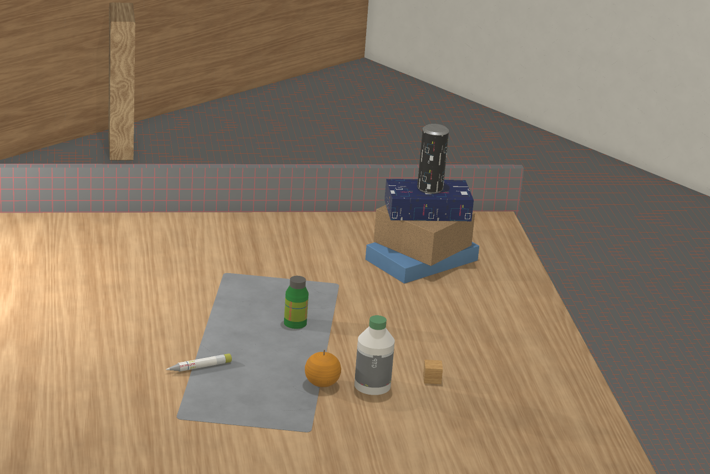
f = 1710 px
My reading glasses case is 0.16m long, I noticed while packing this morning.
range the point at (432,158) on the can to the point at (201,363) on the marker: 0.67m
